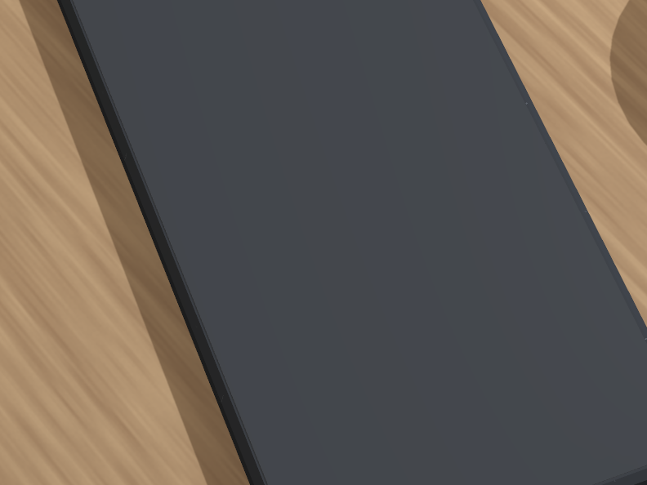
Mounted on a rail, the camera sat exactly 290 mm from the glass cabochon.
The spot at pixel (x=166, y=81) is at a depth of 407 mm.
